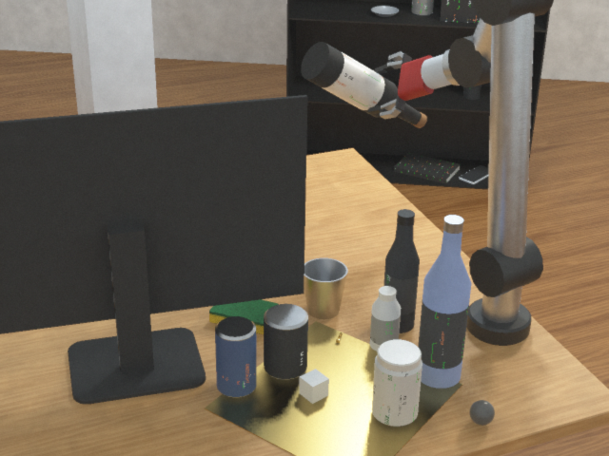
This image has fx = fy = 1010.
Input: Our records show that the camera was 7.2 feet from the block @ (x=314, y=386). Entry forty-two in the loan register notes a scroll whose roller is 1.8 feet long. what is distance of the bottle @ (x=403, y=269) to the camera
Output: 7.8 feet
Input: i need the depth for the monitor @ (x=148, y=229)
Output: 7.1 feet
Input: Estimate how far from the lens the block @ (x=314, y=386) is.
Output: 7.2 feet
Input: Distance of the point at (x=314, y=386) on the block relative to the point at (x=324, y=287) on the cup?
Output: 1 foot
